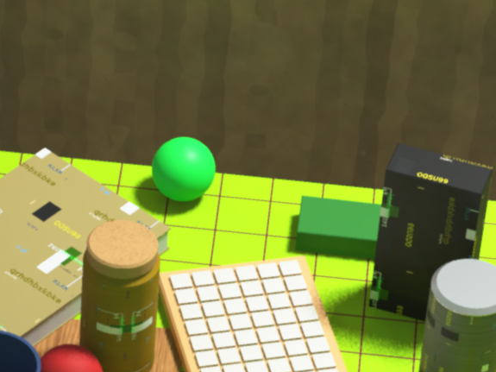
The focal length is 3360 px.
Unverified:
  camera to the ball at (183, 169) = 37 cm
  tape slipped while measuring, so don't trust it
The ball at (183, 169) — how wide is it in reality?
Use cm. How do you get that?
Distance ~ 290.7 cm
Edge pixels: (161, 191), (205, 146)
Size in pixels = sqrt((205 - 161)**2 + (191 - 146)**2) = 63 px
Actual size = distance * size in pixels / focal length = 290.7 * 63 / 3360 = 5.5 cm
